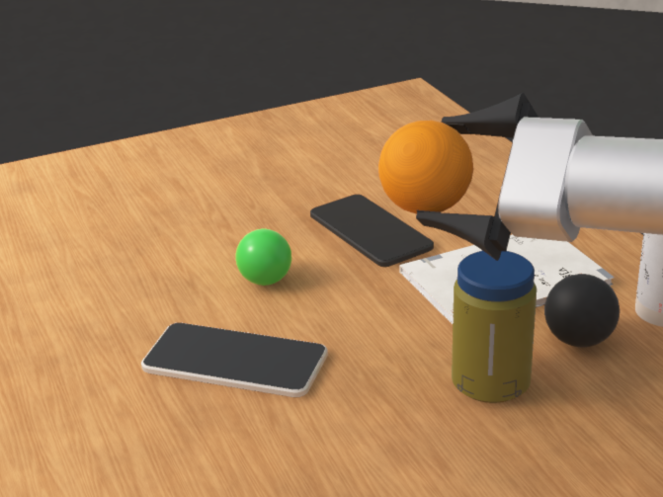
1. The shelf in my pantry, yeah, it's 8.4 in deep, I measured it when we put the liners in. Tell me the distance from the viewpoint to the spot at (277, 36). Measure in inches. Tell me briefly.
Looks like 150.8 in.
